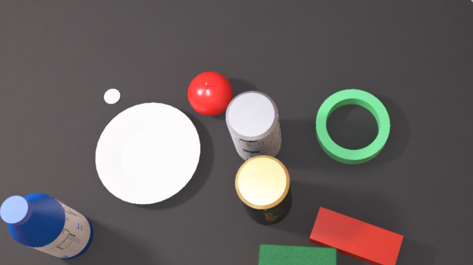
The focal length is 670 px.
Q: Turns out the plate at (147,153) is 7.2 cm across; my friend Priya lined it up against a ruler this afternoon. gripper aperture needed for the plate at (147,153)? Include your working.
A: True span = 7.2 cm (your figure)
Answer: 7.2 cm
